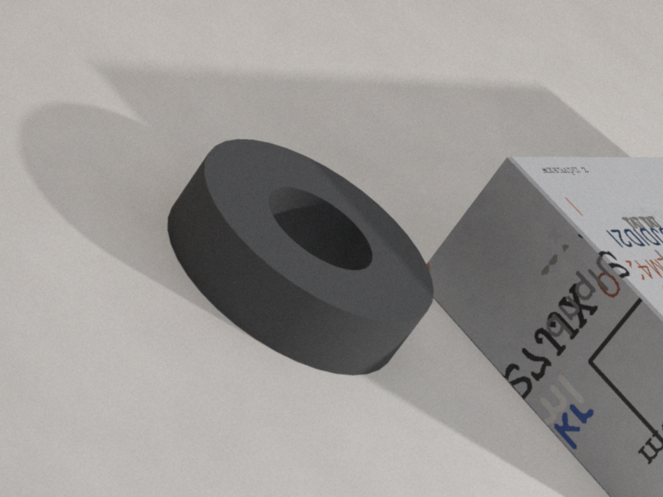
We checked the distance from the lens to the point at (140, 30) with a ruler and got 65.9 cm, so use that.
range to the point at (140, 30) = 65.9 cm.
